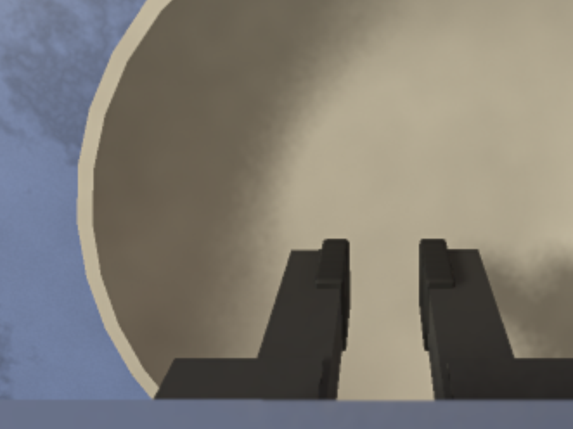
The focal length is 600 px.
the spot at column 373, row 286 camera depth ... 15 cm
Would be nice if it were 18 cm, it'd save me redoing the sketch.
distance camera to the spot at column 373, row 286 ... 15 cm
